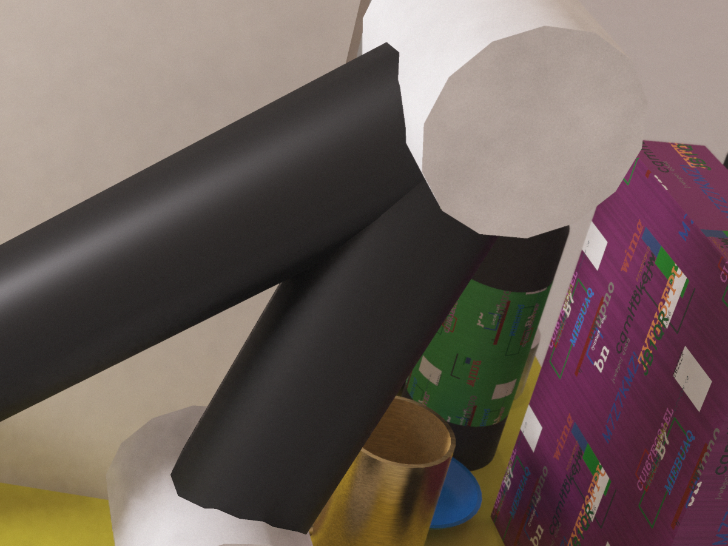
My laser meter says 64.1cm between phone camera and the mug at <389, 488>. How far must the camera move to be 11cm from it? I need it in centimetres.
53.1cm
